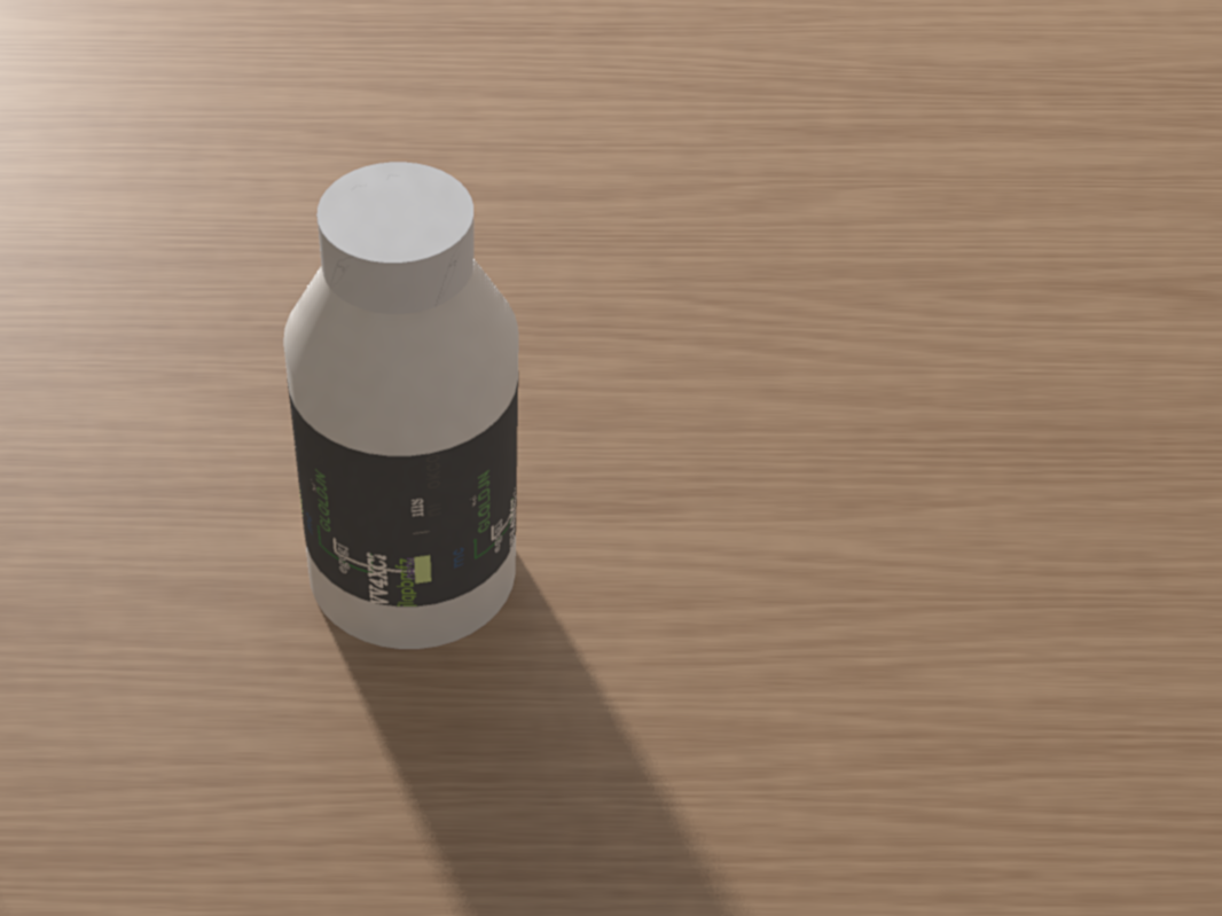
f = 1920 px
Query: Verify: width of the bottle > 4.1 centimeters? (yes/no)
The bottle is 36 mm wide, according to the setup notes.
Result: No.
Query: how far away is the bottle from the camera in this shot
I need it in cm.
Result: Roughly 29.2 centimeters.
